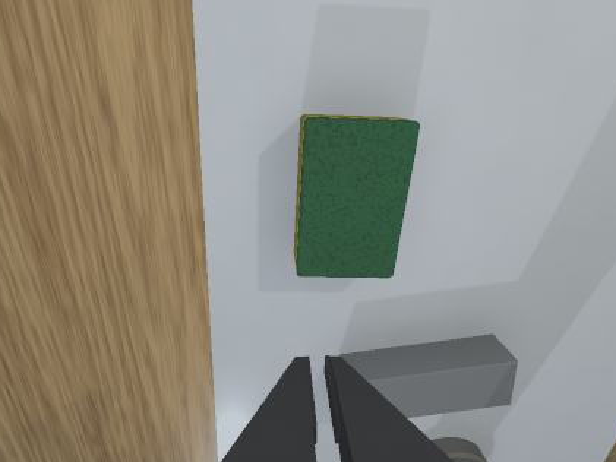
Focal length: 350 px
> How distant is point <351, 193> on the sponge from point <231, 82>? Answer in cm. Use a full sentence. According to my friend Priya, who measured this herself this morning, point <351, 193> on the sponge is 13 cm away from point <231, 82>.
A string stretched from point <351, 193> on the sponge to point <231, 82> would measure 13 cm.
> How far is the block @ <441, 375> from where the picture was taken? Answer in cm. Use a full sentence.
The camera is separated from the block @ <441, 375> by 36 cm.
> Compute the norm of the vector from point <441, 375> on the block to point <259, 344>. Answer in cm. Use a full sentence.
Measured point to point, point <441, 375> on the block and point <259, 344> are 19 cm apart.
